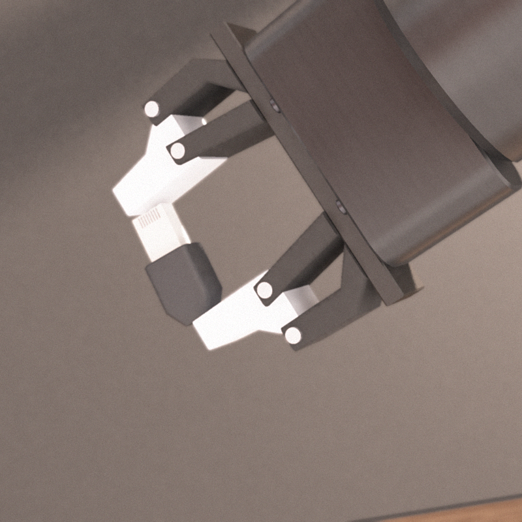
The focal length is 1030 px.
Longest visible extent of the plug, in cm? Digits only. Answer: 3.6
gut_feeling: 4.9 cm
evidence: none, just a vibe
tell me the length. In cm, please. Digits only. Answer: 3.6
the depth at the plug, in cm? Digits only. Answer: 31.2
